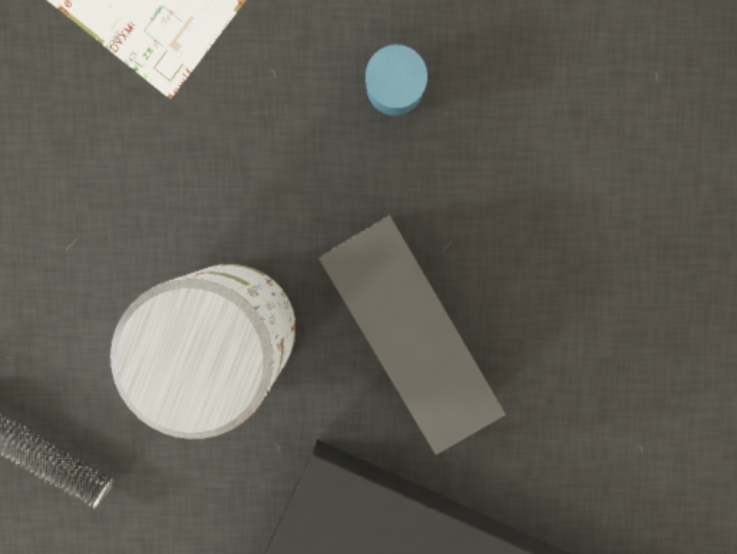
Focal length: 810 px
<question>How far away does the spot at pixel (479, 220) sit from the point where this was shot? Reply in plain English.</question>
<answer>The camera sees the spot at pixel (479, 220) at a depth of 0.471 meters.</answer>
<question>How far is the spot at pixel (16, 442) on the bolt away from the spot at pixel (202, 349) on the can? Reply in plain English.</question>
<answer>The Euclidean distance from the spot at pixel (16, 442) on the bolt to the spot at pixel (202, 349) on the can measures 0.168 meters.</answer>
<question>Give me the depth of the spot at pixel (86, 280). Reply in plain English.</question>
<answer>Along the camera's viewing axis, the spot at pixel (86, 280) is 0.477 meters out.</answer>
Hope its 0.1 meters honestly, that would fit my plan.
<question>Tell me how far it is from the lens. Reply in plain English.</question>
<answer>The distance between the lens and the spot at pixel (86, 280) is 0.477 meters.</answer>
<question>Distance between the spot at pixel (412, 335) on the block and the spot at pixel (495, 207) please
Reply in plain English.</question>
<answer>The distance from the spot at pixel (412, 335) on the block to the spot at pixel (495, 207) is 0.095 meters.</answer>
